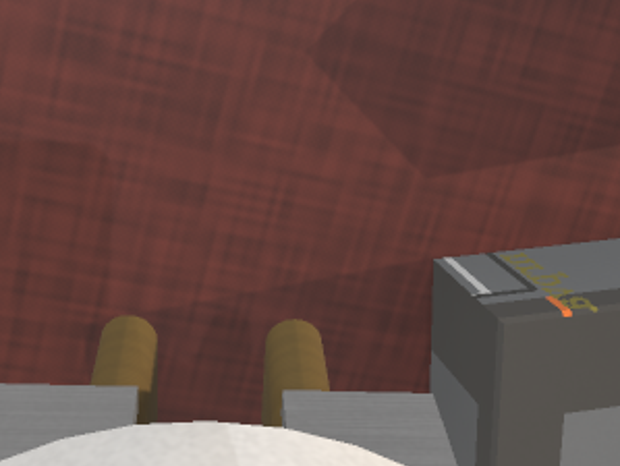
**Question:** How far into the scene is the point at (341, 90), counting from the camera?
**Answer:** The point at (341, 90) sits about 166 millimeters away.

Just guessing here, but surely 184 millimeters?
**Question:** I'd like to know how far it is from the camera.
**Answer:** Roughly 166 millimeters.

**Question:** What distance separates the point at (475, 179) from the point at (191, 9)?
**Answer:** The distance is about 61 millimeters.

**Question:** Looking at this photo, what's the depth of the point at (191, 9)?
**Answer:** Roughly 155 millimeters.

